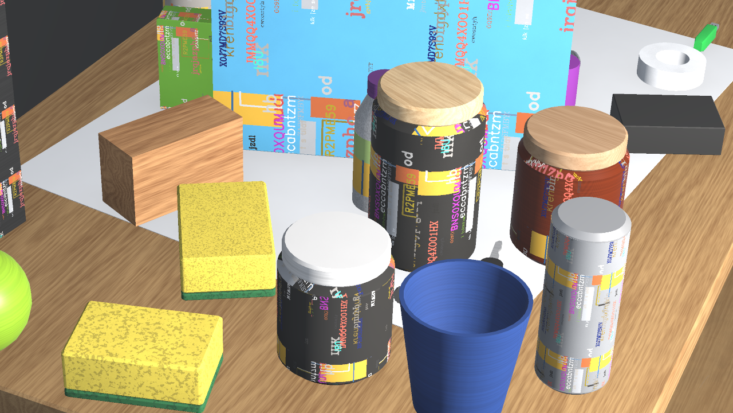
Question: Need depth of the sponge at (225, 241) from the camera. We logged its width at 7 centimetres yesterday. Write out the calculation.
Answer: Physical size = 7.0 cm, as given
Endpoints: (178, 242), (272, 238)
Size in pixels = sqrt((272 - 178)^2 + (242 - 238)^2) = 94 px
Focal length: about 1580 px
Distance from the camera = focal length * physical size / size in pixels = 1580 * 7.0 / 94 = 117.7 cm
